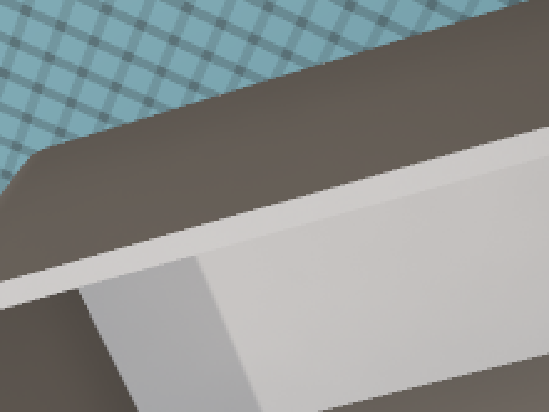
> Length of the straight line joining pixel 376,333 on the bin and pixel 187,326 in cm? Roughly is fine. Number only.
6
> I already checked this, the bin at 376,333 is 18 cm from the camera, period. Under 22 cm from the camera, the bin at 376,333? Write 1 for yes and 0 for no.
1
